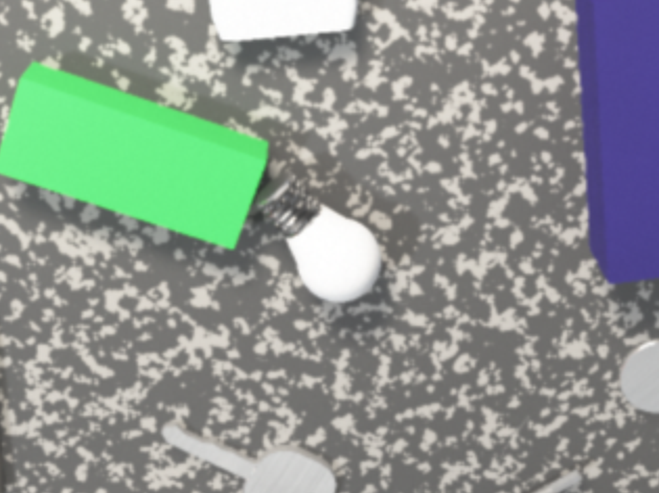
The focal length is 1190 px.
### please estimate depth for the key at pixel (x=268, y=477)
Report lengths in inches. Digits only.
15

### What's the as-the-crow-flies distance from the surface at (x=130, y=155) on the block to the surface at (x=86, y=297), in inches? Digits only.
2.2

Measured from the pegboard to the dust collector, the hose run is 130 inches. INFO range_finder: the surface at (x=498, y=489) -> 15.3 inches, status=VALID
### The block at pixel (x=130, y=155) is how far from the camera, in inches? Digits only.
12.7

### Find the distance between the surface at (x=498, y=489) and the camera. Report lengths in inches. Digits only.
15.3

